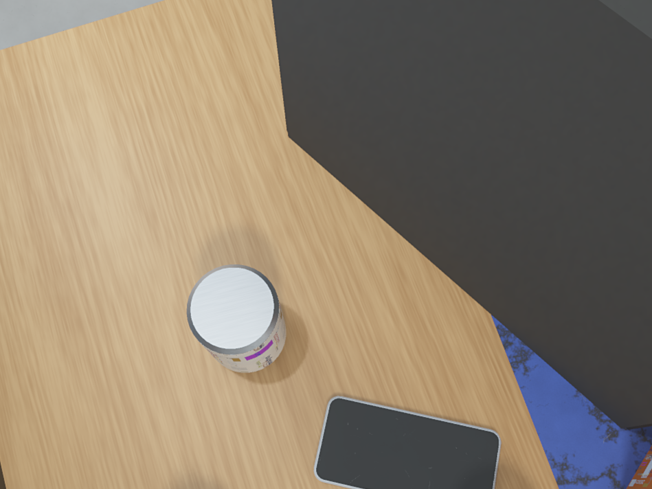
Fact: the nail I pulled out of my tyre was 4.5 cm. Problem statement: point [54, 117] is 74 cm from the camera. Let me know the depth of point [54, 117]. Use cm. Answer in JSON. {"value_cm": 74}
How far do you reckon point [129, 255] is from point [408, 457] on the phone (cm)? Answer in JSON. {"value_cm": 32.5}
